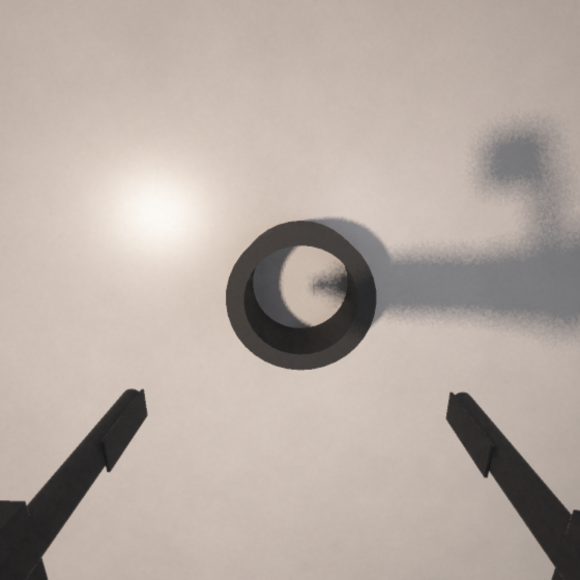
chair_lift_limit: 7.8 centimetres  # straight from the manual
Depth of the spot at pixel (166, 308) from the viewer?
27.5 centimetres.
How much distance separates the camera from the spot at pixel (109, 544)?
35 centimetres.
